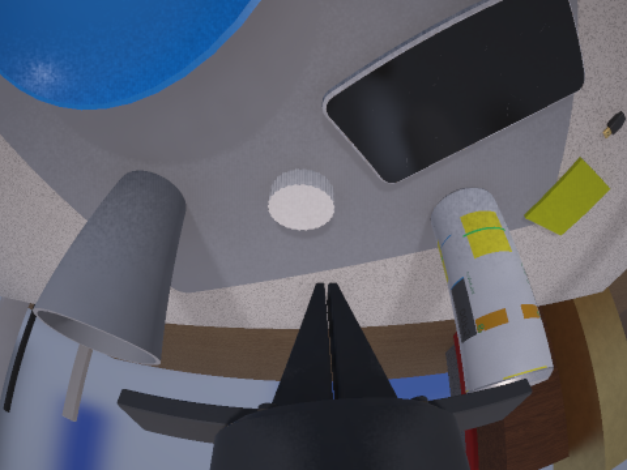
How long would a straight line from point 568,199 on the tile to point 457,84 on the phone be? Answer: around 163 mm
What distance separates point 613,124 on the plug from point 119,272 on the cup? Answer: around 330 mm
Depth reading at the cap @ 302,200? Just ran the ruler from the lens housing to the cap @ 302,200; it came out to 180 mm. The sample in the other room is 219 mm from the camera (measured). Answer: 180 mm
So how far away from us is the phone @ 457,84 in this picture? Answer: around 120 mm
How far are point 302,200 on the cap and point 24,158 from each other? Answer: around 242 mm
